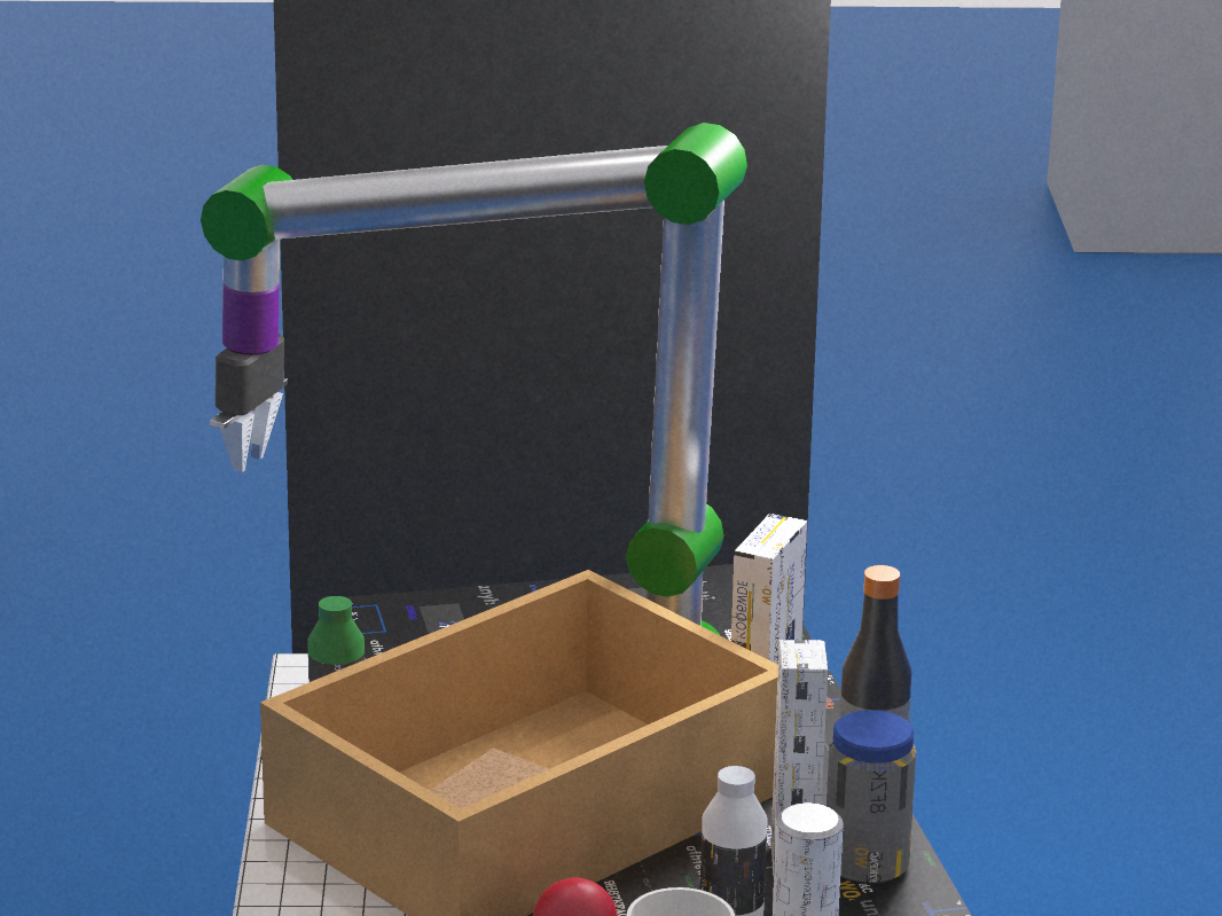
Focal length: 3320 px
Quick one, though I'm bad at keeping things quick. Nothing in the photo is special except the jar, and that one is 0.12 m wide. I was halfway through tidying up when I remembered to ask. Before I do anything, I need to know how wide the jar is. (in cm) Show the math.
Physical size = 12.0 cm (given)
So the width is 12.0 cm.
